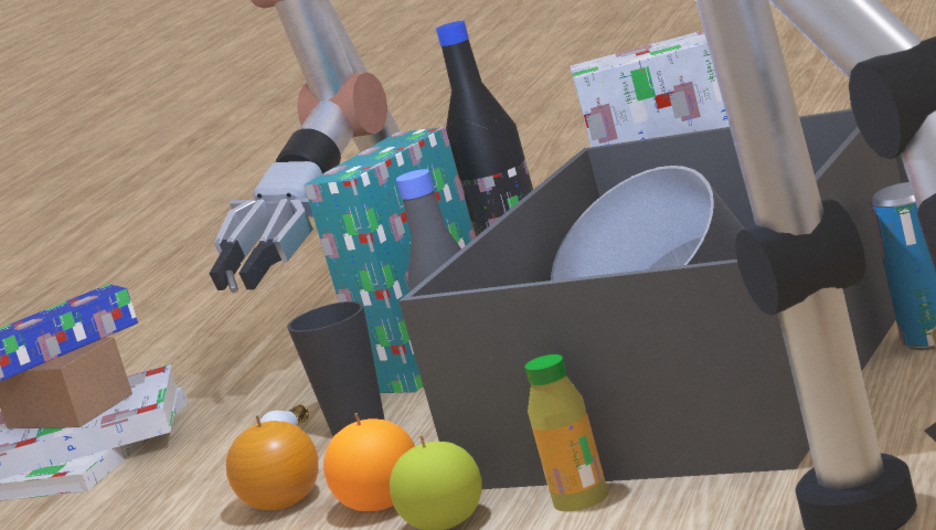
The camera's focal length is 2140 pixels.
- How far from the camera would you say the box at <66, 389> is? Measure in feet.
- 6.7ft.
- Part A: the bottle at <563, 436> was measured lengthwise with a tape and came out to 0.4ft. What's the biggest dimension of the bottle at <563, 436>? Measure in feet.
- 0.4ft.
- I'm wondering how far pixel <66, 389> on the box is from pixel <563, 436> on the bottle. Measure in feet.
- 2ft.
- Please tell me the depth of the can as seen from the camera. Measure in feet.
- 5.8ft.
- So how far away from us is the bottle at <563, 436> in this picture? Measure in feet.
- 5.4ft.
